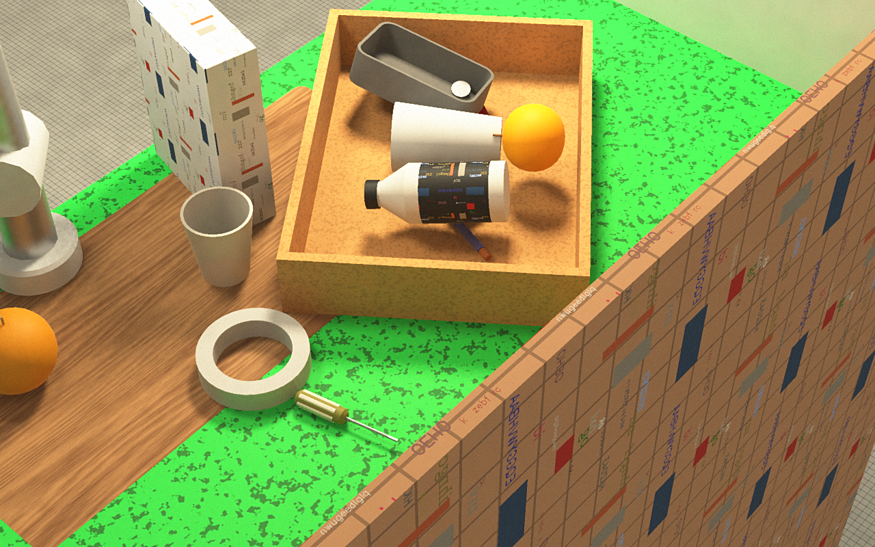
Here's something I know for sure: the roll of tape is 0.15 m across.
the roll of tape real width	0.15 m.
